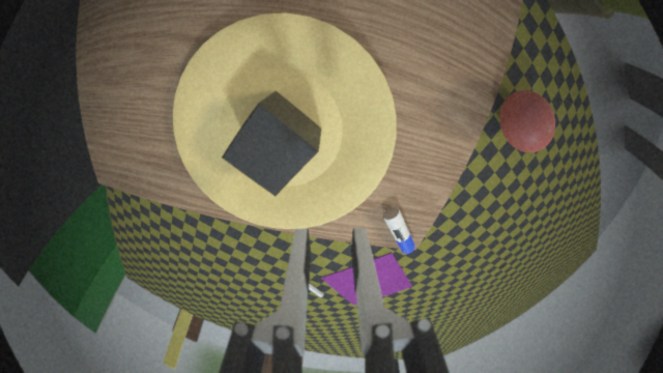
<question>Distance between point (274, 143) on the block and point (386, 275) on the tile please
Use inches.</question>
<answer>The distance from point (274, 143) on the block to point (386, 275) on the tile is 10 inches.</answer>
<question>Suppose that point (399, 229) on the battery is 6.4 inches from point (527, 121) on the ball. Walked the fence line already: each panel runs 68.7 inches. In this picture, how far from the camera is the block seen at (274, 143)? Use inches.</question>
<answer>The camera sees the block seen at (274, 143) at a depth of 5.3 inches.</answer>
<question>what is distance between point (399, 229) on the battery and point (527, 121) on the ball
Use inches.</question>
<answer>The vector from point (399, 229) on the battery to point (527, 121) on the ball has a length of 6.4 inches.</answer>
